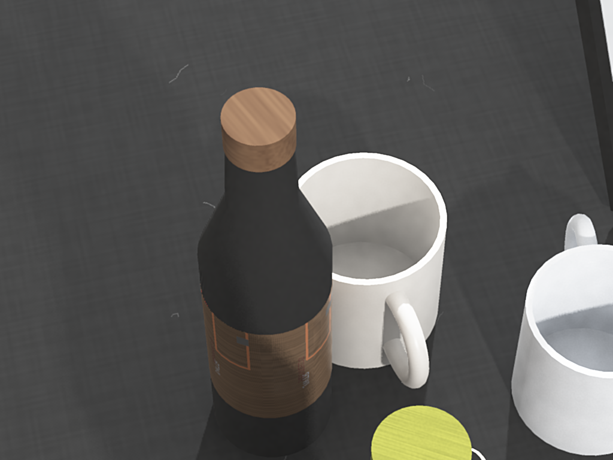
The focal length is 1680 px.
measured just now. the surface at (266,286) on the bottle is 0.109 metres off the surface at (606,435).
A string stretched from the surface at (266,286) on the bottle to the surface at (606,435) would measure 0.109 metres.
